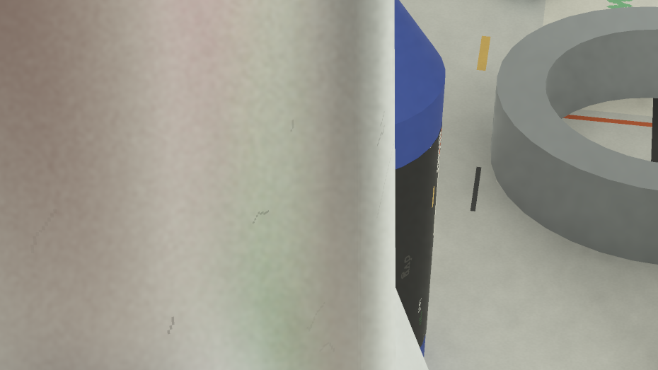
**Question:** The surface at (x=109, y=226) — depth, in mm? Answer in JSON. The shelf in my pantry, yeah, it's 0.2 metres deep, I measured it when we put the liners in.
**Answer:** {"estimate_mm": 286}

